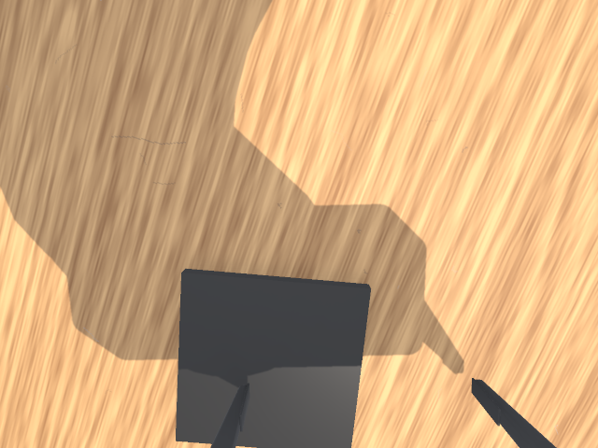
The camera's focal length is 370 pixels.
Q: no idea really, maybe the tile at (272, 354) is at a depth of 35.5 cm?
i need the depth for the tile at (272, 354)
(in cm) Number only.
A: 12.5
